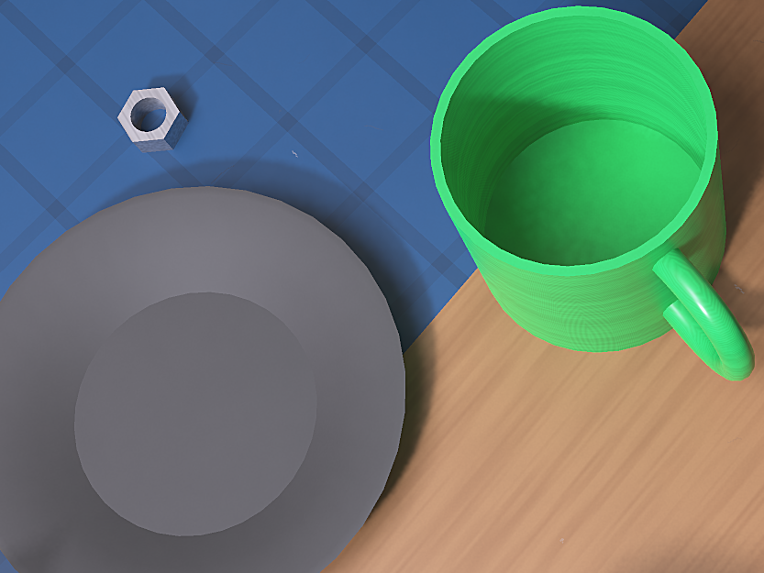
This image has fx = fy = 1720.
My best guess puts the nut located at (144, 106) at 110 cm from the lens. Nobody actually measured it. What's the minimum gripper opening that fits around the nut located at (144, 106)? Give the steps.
Distance from the camera ≈ 59.2 cm
Edges: (128, 135), (177, 105)
Size in the image = √((177 - 128)² + (135 - 105)²) = 57 px
Real size = distance from the camera × size in the image / focal length = 59.2 × 57 / 1720 = 2.0 cm
